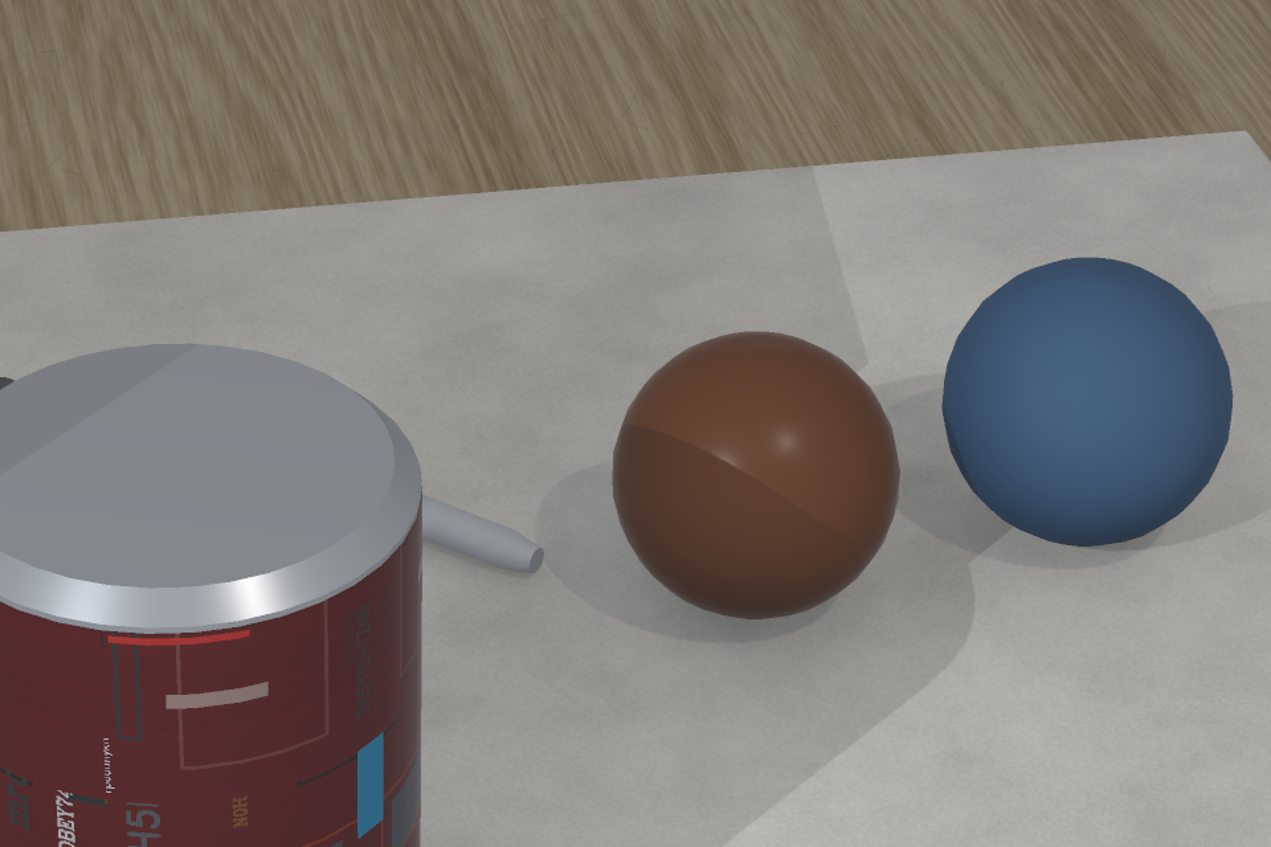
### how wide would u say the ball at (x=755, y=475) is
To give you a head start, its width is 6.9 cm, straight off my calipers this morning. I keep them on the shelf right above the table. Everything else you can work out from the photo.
Width-wise, the ball at (x=755, y=475) comes in at 6.9 cm.

